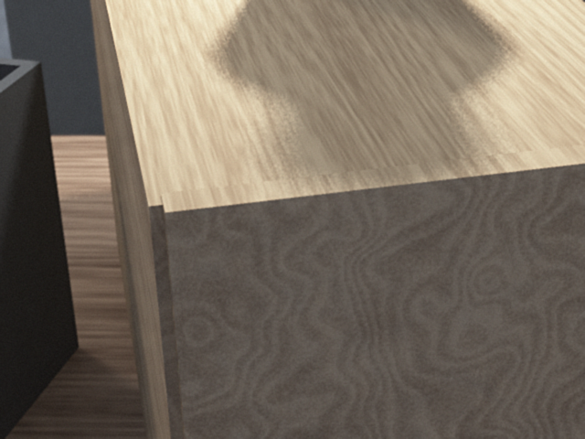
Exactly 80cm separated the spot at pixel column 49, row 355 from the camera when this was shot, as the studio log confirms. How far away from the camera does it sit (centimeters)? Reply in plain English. Based on your figure, 80cm.
